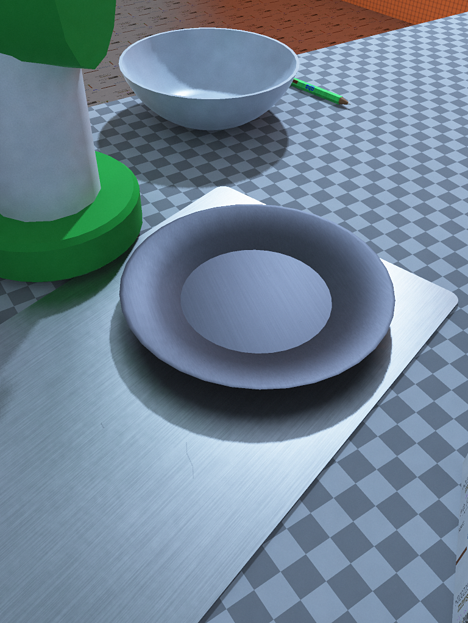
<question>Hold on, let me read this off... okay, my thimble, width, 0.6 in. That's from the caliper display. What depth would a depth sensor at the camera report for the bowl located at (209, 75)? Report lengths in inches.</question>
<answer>26 in</answer>
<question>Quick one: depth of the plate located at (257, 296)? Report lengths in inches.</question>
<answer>16.3 in</answer>
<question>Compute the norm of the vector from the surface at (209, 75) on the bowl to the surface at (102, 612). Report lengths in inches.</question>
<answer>22.2 in</answer>
